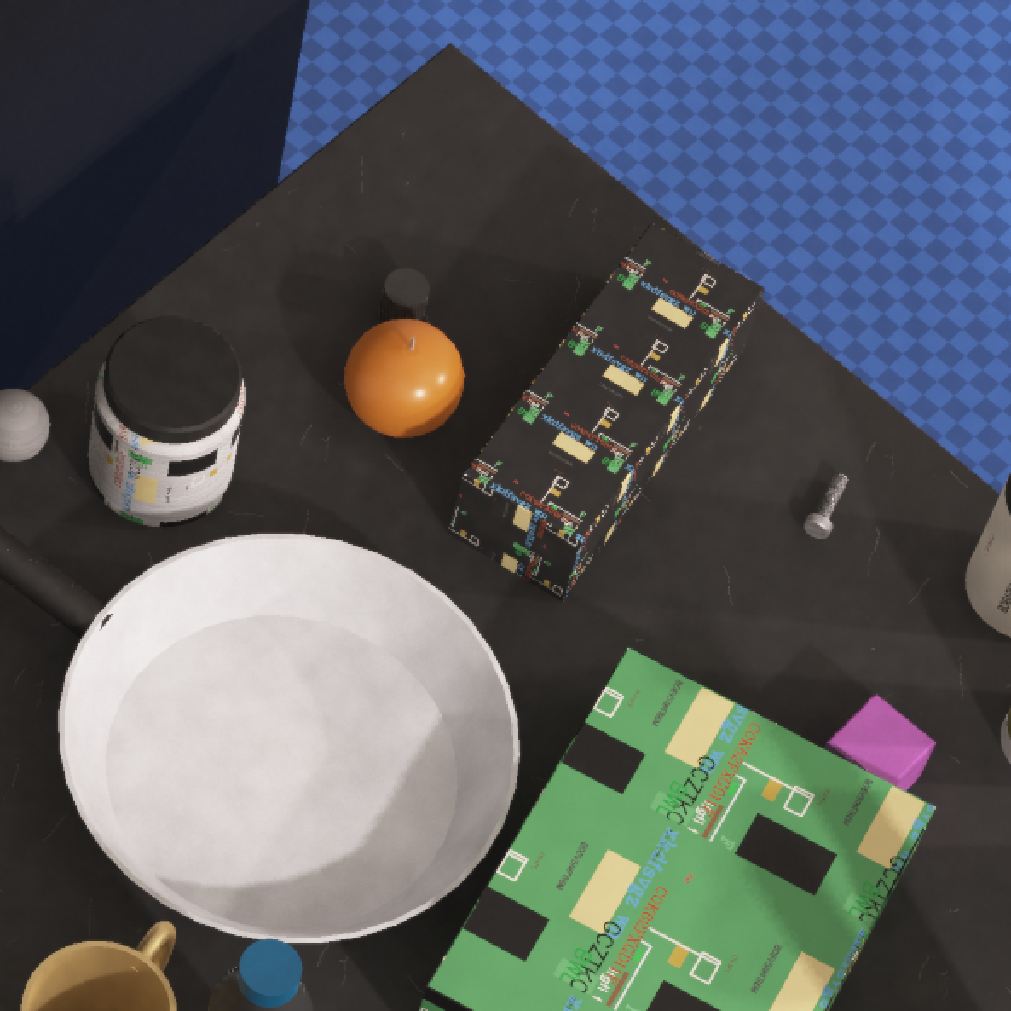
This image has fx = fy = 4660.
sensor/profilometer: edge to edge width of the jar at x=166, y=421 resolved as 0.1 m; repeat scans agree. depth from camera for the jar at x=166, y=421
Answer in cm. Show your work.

Real size ≈ 10.0 cm, as given
Endpoints: (94, 409), (237, 433)
Size in pixels = √((237 − 94)² + (433 − 409)²) = 145 px
Depth = focal length × real size ÷ size in pixels = 4660 × 10.0 ÷ 145 = 321.4 cm
